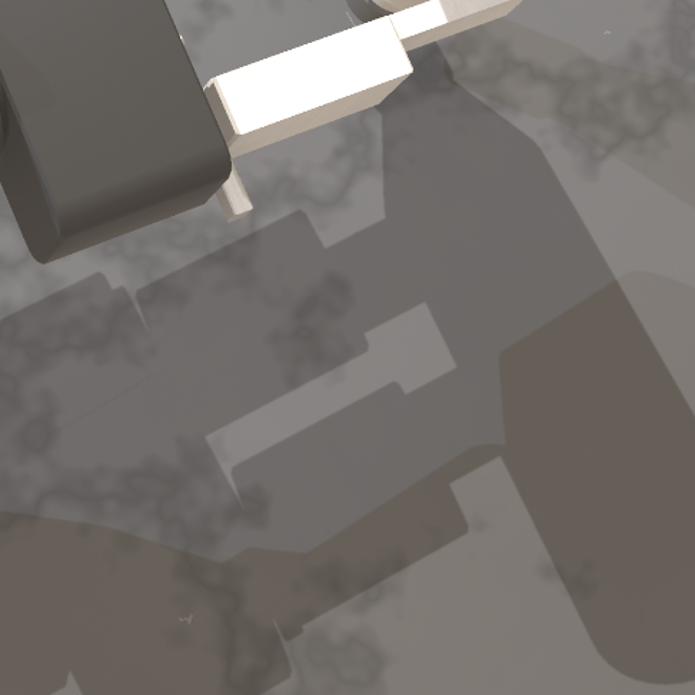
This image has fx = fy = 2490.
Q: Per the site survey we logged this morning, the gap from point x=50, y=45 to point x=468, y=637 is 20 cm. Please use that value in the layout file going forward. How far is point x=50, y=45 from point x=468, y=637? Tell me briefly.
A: Straight line: 20 cm.
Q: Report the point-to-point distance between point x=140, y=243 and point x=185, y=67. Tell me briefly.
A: Straight line: 11.2 cm.
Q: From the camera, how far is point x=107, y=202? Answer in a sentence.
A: It's 58.4 cm away.
